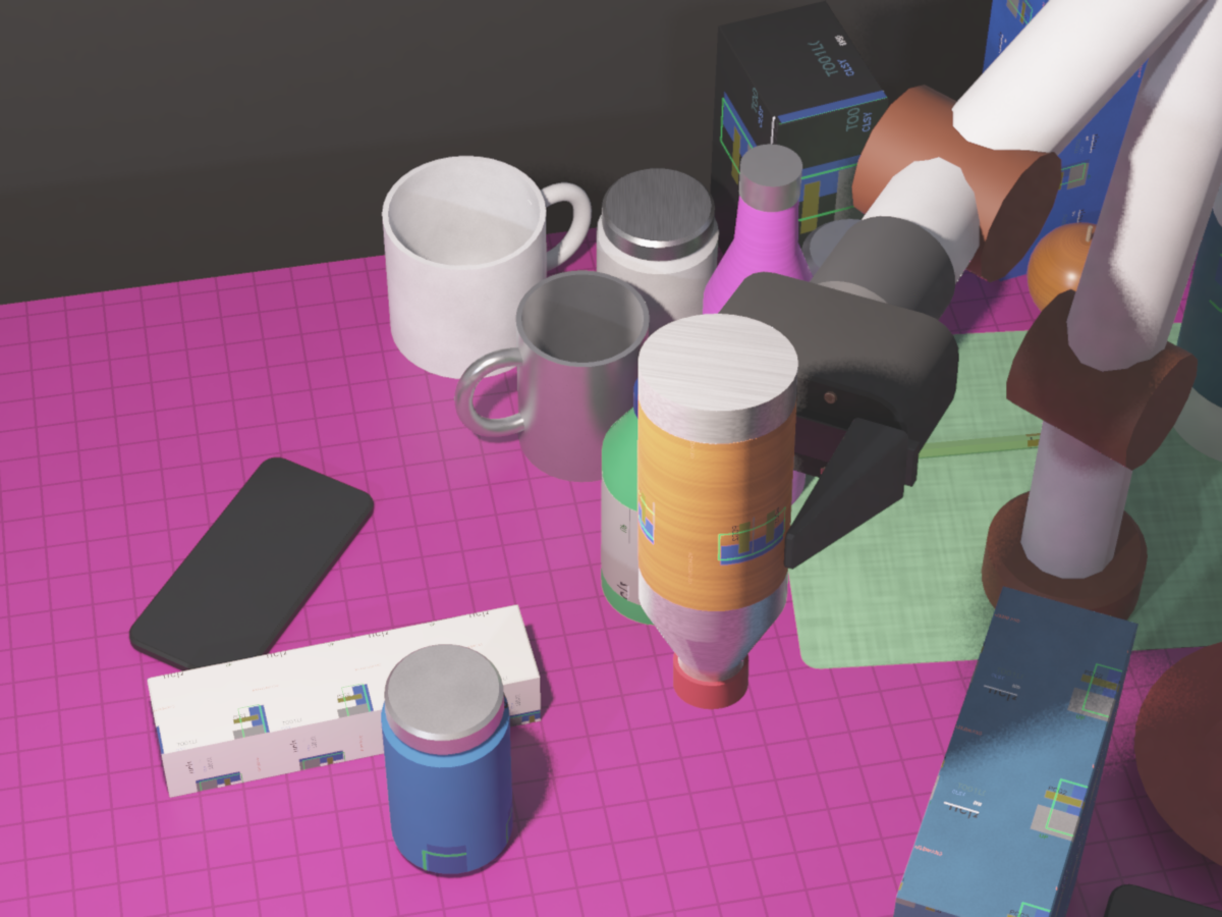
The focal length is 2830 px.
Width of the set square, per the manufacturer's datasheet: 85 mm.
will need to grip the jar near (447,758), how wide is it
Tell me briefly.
Measured across, the jar near (447,758) comes to 59 mm.

